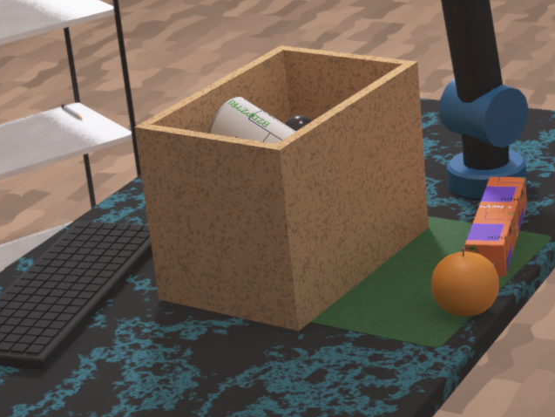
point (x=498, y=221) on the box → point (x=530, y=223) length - 0.1m
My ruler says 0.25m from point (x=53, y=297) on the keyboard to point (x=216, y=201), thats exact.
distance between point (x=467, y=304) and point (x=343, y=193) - 0.2m
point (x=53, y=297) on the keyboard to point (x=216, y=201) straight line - 0.25m
